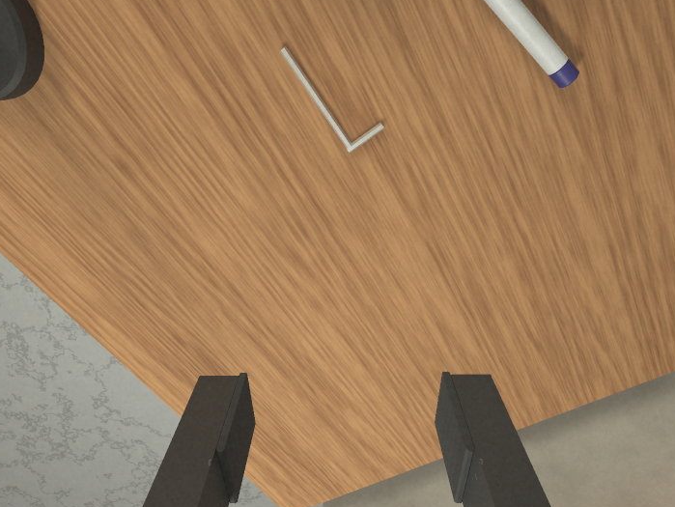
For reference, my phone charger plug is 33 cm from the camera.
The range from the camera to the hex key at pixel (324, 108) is 28 cm.
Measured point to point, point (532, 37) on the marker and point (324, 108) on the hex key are 14.5 cm apart.
